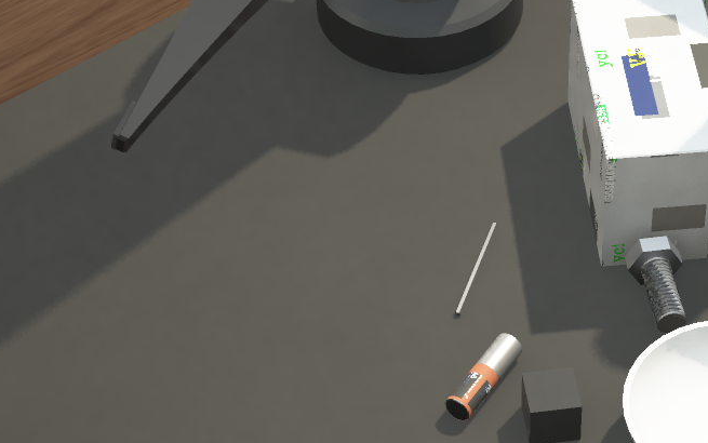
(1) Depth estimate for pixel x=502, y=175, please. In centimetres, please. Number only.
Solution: 114.9
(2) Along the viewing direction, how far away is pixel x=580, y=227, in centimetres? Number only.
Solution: 111.9
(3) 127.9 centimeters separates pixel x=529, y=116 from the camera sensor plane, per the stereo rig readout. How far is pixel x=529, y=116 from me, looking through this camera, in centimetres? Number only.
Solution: 127.9
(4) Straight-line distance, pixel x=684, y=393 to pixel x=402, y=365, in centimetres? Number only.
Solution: 15.3
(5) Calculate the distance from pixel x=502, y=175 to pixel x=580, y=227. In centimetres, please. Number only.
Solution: 6.2
